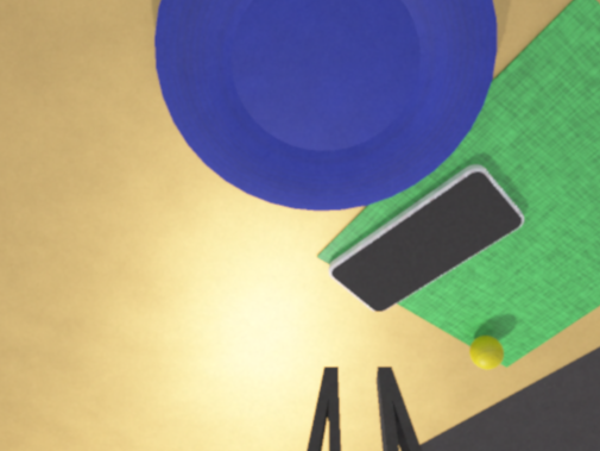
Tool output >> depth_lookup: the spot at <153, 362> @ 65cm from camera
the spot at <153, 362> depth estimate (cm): 65
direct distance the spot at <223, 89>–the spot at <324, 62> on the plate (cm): 8.4
